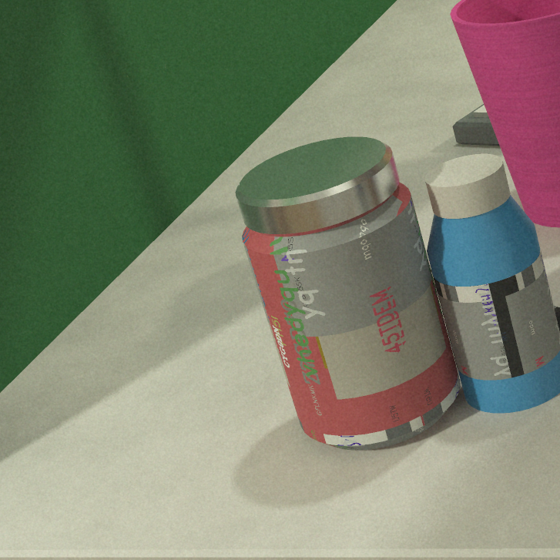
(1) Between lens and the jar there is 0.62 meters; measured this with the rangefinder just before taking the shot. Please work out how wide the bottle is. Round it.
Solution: Approx. 0.05 meters.
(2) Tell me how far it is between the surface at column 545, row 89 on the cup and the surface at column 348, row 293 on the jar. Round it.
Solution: Approx. 0.21 meters.
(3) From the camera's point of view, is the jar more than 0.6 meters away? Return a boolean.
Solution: True
